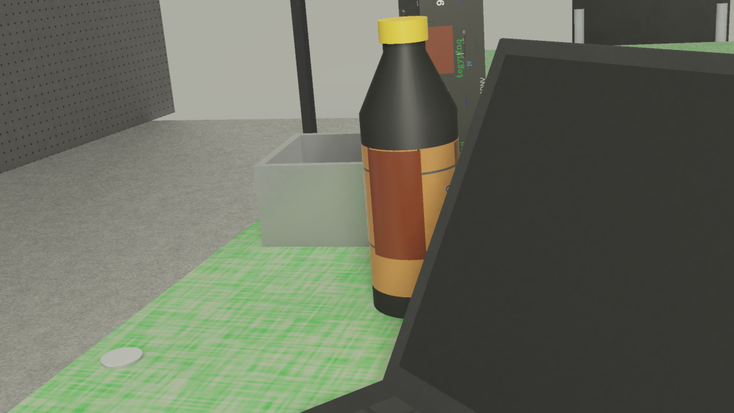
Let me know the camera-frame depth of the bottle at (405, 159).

51.7 cm

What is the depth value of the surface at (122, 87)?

560.9 cm

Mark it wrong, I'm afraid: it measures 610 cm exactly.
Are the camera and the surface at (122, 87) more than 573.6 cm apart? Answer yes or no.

yes

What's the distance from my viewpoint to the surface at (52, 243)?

375.3 cm

